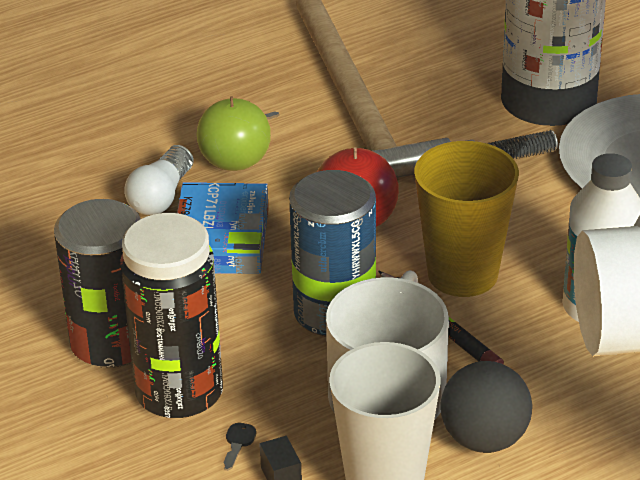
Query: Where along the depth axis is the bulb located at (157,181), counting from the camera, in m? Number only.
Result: 1.57
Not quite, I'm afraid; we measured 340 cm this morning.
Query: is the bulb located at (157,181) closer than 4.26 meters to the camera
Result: Yep
